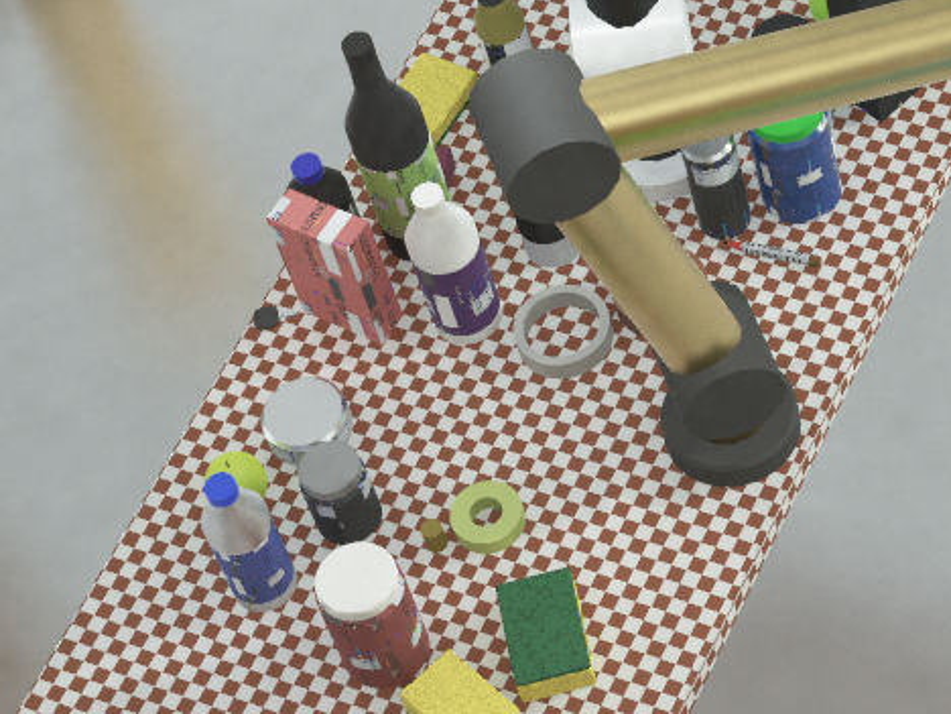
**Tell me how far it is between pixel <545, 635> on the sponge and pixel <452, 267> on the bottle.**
about 0.38 m

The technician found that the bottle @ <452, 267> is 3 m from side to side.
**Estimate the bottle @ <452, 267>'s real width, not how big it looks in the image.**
It looks closer to 0.07 m, so I'd double-check that 3 m.

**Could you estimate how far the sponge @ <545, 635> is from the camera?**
about 3.29 m

